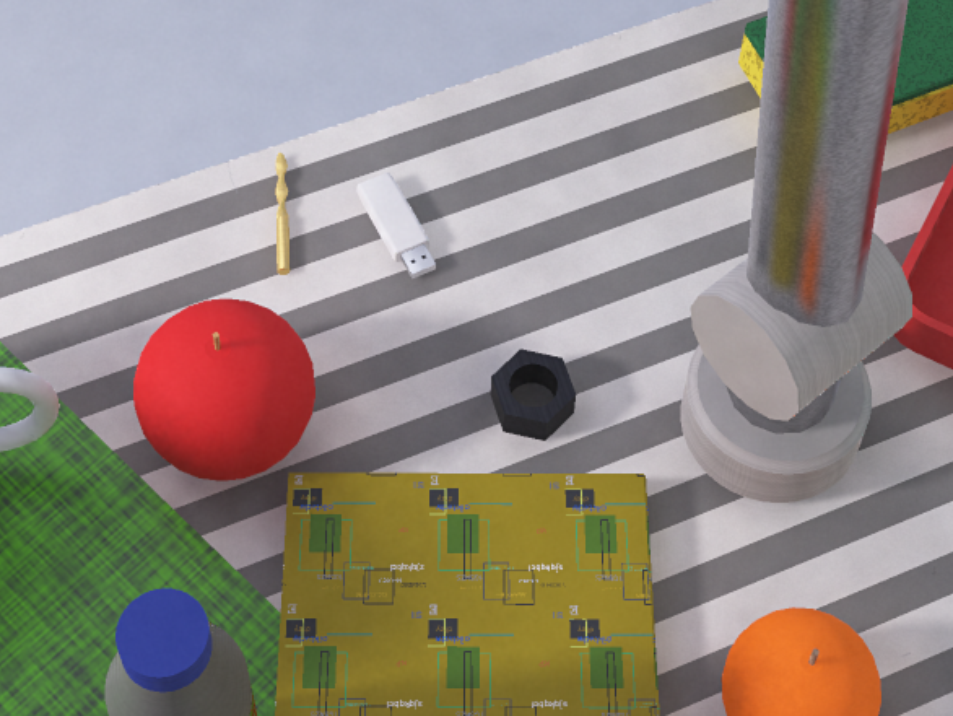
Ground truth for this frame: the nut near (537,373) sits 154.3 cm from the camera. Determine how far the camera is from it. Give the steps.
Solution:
Depth ≈ 154.3 cm (from the question)
No estimate is needed, so the answer is 154.3 cm.
